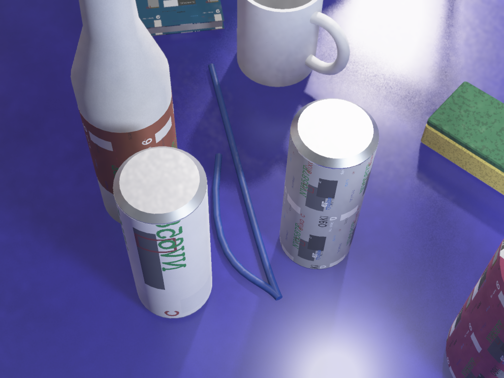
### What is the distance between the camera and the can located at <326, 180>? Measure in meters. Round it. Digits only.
0.44

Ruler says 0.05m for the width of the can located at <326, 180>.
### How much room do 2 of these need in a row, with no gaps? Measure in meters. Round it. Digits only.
0.1

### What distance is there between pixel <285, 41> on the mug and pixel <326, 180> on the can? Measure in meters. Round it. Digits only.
0.18

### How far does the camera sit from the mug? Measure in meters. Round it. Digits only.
0.58

